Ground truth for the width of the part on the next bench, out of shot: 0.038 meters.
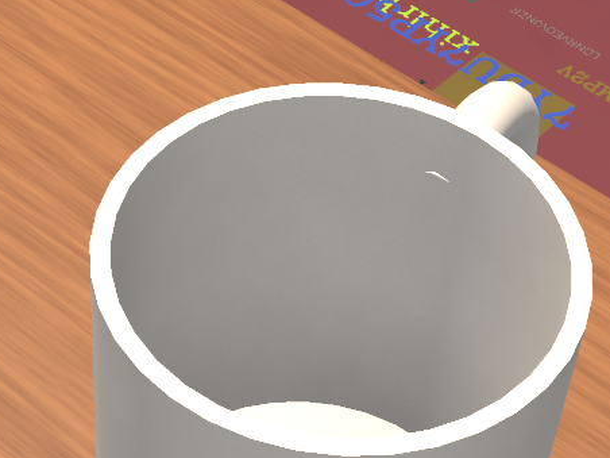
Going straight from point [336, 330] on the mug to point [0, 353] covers 0.07 meters.
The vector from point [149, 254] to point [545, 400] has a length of 0.07 meters.
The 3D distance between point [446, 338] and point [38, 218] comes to 0.1 meters.
